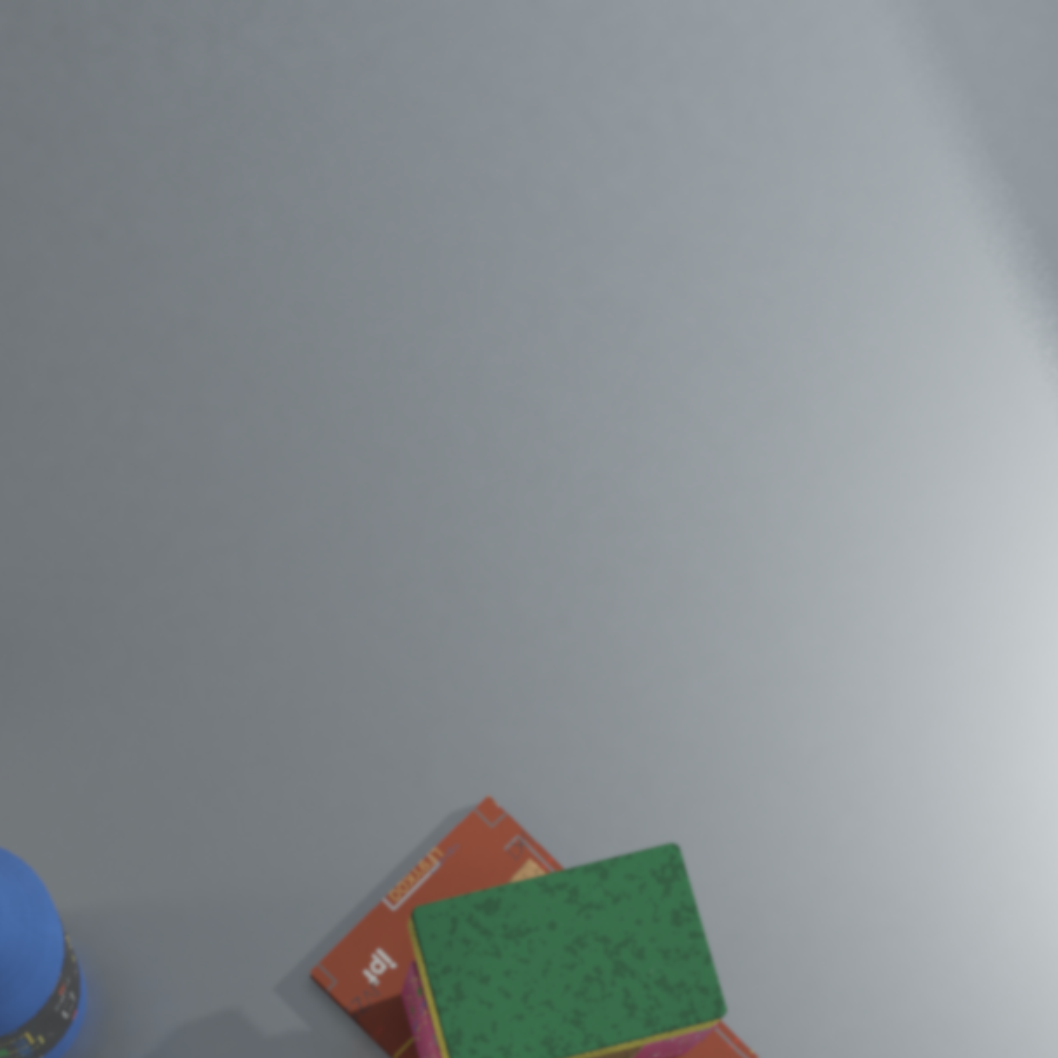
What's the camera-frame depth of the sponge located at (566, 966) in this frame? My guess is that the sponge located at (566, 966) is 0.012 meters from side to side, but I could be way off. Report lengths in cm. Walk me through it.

Physical size ≈ 7.5 cm
Edge pixels: (544, 874), (589, 1056)
Size in the image = sqrt((589 - 544)^2 + (1056 - 874)^2) = 187 px
Focal length ≈ 2910 px
Depth = focal length * physical size / size in the image = 2910 * 7.5 / 187 = 116.7 cm
